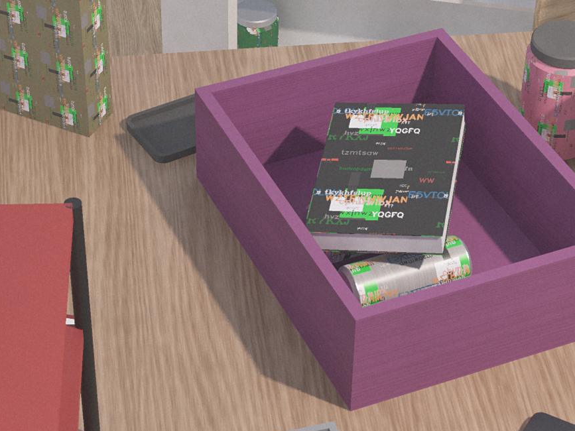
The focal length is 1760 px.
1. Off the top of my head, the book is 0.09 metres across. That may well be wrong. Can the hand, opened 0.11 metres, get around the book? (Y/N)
N
